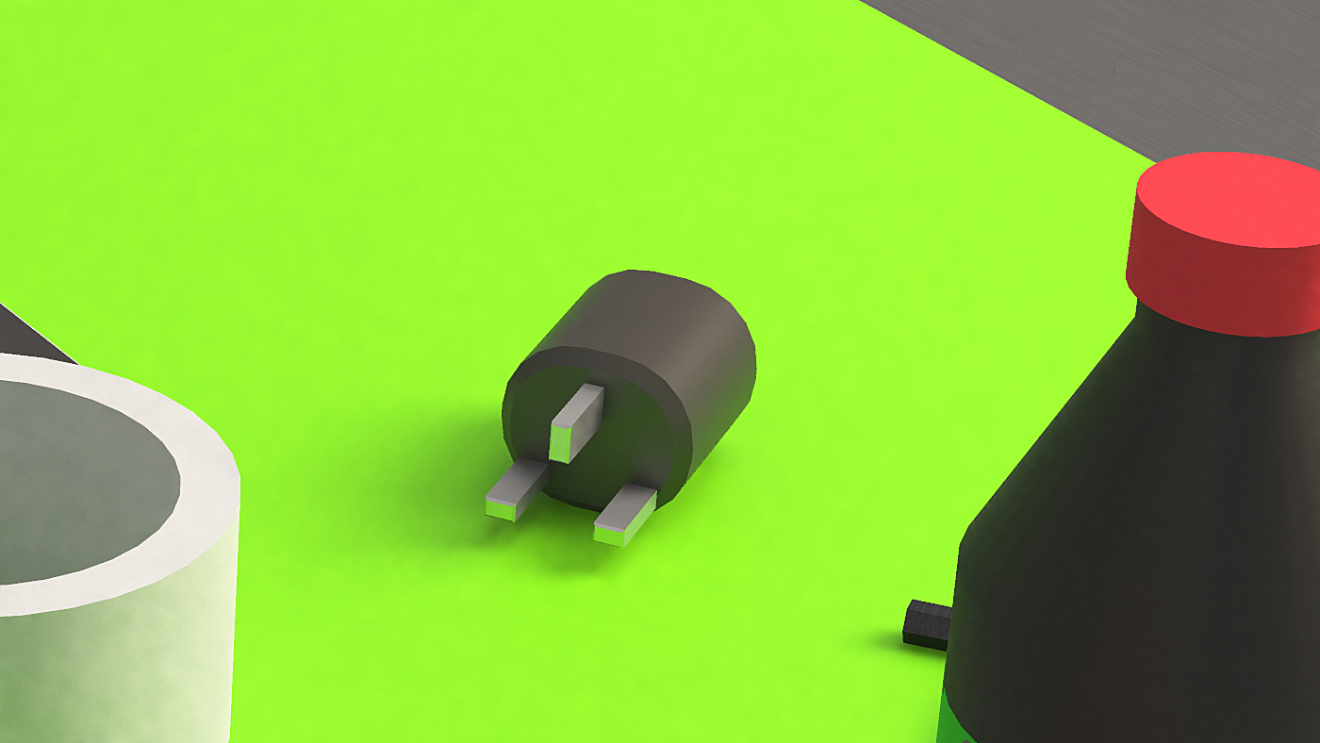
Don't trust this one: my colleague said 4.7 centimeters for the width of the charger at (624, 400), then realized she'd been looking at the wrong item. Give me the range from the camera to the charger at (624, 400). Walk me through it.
Physical size ≈ 5.3 cm
Edges: (547, 494), (710, 288)
Size in pixels = √((710 − 547)² + (494 − 288)²) = 263 px
Focal length ≈ 5210 px
Distance = focal length × physical size ÷ size in pixels = 5210 × 5.3 ÷ 263 = 105.0 cm
